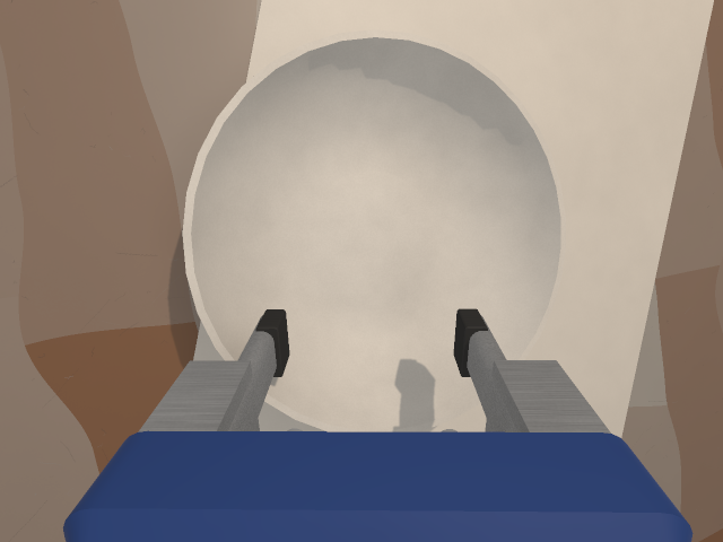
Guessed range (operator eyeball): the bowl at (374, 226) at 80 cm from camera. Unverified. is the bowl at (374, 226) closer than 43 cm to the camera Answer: yes
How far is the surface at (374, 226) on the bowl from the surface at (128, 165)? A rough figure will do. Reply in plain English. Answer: It's about 12 cm.
